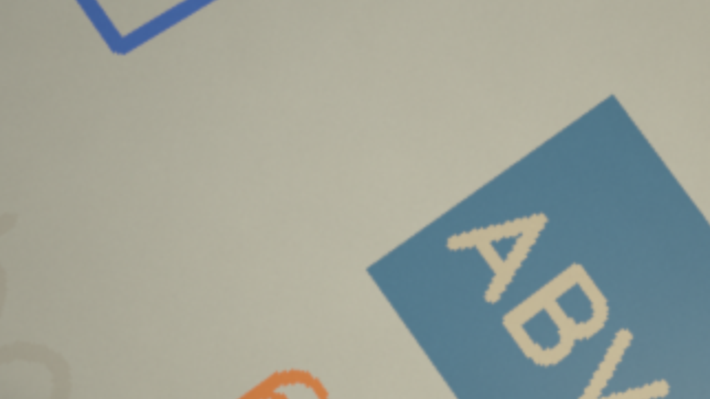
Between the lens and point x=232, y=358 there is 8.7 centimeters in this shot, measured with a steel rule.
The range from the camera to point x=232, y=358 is 8.7 centimeters.
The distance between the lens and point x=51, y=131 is 9.1 centimeters.
